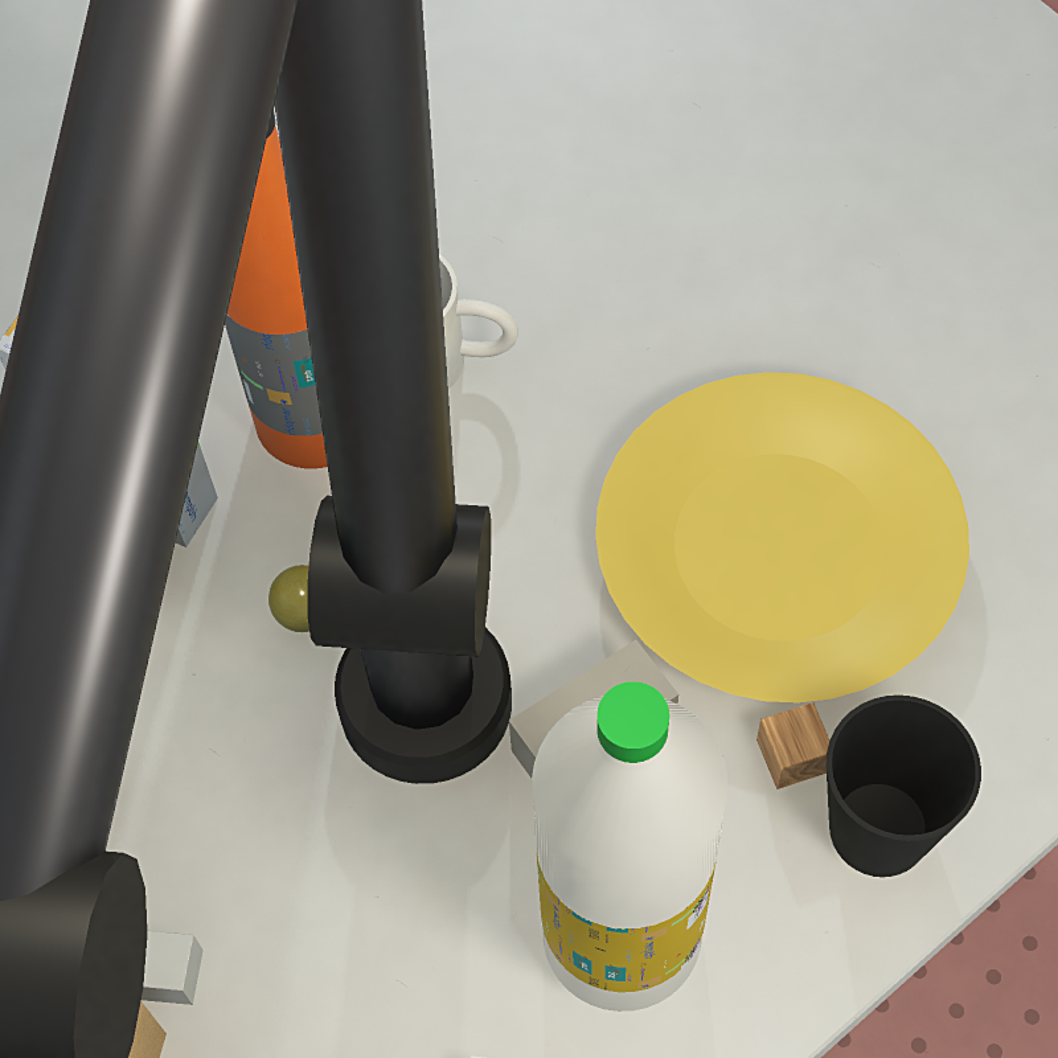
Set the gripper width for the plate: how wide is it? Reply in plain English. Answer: The true width of the plate is 22.3 cm.
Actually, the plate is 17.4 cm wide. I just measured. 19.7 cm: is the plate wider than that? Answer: no
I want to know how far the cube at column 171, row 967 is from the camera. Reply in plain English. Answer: The z-distance from the camera to the cube at column 171, row 967 is 81.6 cm.
